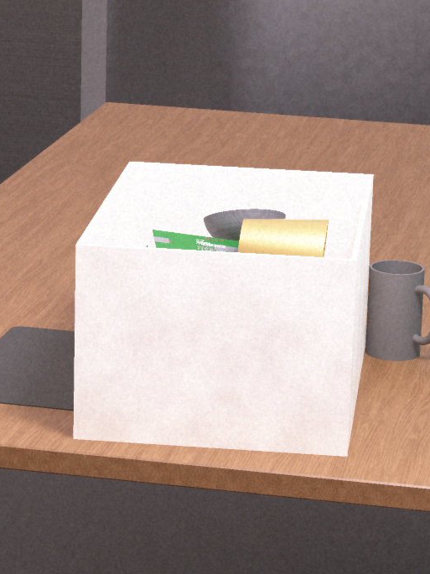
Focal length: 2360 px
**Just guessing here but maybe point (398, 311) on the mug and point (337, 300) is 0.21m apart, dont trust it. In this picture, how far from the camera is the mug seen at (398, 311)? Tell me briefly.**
2.87m or so.

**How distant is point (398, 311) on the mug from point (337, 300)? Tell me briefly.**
My estimate is 0.37m.

